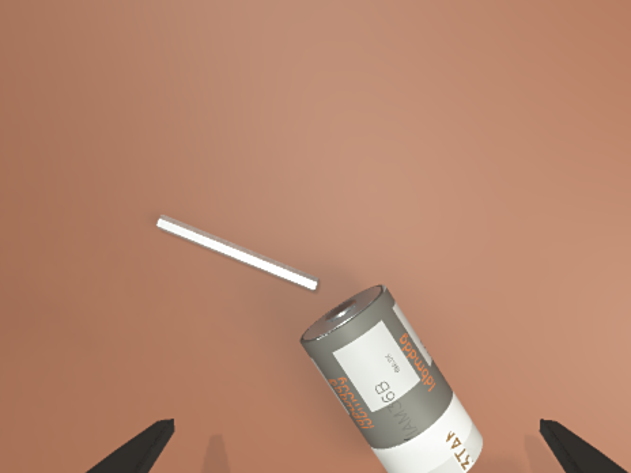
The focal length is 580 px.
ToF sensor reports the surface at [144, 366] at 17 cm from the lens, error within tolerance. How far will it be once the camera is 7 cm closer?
10 cm
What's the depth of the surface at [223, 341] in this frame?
17 cm
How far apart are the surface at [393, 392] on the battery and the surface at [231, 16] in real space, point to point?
11 cm
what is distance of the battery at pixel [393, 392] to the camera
14 cm
